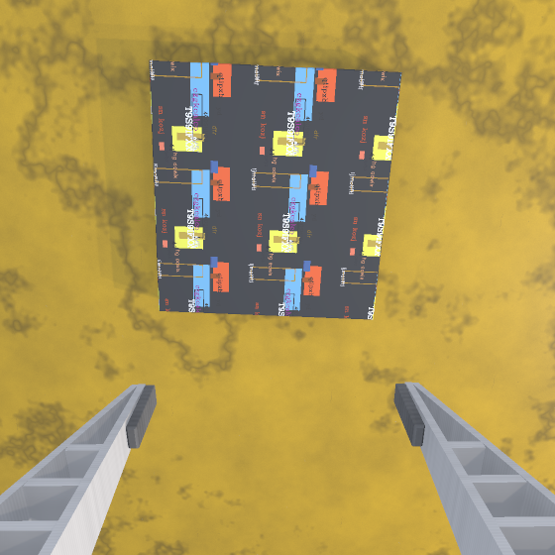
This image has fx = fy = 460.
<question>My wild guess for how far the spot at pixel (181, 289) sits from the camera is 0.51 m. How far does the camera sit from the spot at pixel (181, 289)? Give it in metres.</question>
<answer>0.39</answer>
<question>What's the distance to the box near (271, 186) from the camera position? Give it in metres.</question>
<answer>0.364</answer>
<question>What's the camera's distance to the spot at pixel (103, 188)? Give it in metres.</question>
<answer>0.392</answer>
